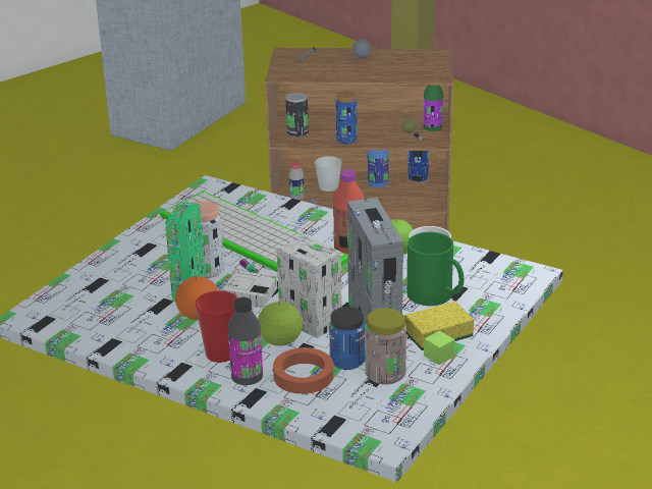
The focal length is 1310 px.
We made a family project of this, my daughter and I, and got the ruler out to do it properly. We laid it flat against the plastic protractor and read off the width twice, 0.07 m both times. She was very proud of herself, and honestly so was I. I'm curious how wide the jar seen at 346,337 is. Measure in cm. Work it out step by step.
Depth ≈ 230.4 cm
Edges: (329, 338), (364, 338)
Span in pixels = 364 − 329 = 35 px
Physical span = depth × span in pixels / focal length = 230.4 × 35 / 1310 = 6.2 cm
